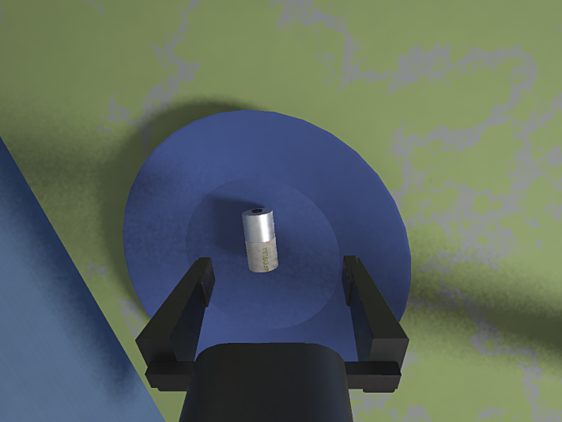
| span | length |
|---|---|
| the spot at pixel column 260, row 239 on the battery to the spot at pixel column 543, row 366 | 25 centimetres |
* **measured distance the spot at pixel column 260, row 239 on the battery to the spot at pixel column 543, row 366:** 25 centimetres.
